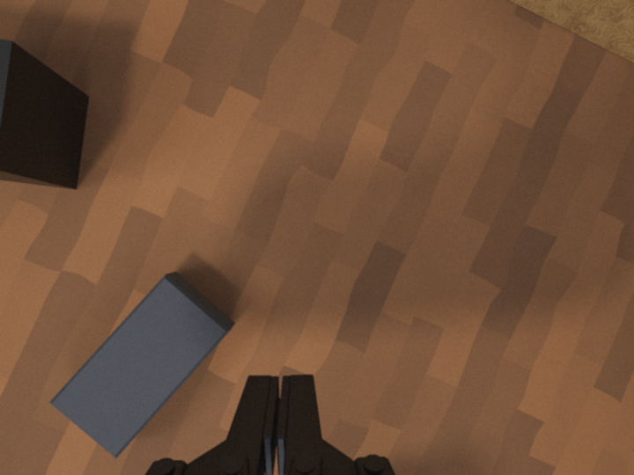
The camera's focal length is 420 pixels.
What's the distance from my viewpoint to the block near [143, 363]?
Seen from the camera, the block near [143, 363] lies at a depth of 163 mm.
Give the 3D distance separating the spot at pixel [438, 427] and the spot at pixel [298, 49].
The spot at pixel [438, 427] and the spot at pixel [298, 49] are 180 mm apart.
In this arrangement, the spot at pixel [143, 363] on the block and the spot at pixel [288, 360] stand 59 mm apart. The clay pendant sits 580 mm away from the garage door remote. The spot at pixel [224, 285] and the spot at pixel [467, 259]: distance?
Going straight from the spot at pixel [224, 285] to the spot at pixel [467, 259] covers 109 mm.
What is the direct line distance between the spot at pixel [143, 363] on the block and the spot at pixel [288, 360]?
The direct distance between the spot at pixel [143, 363] on the block and the spot at pixel [288, 360] works out to 59 mm.
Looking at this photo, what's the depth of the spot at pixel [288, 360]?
The z-distance from the camera to the spot at pixel [288, 360] is 183 mm.
